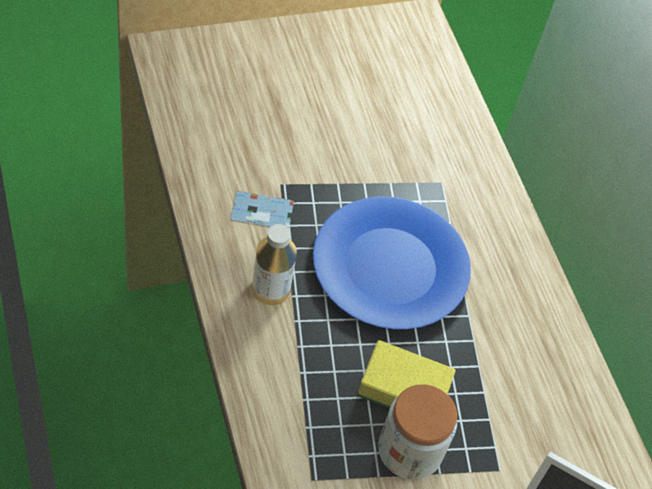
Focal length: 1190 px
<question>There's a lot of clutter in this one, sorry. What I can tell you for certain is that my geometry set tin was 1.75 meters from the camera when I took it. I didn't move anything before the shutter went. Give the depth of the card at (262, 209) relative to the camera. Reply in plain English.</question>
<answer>The card at (262, 209) sits about 1.75 meters away.</answer>
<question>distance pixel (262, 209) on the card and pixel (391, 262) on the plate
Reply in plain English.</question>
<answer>Approximately 0.21 meters.</answer>
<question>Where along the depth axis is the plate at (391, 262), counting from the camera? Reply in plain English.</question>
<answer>Close to 1.72 meters.</answer>
